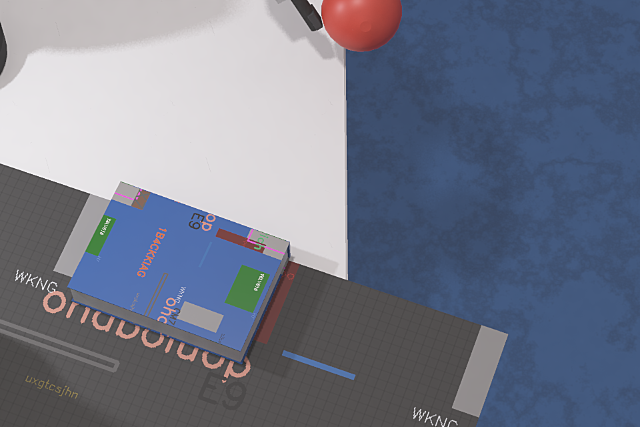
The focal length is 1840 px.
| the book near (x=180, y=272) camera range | 1.71 m |
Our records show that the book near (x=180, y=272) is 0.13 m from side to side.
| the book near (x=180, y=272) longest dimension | 0.19 m |
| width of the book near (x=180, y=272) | 0.13 m |
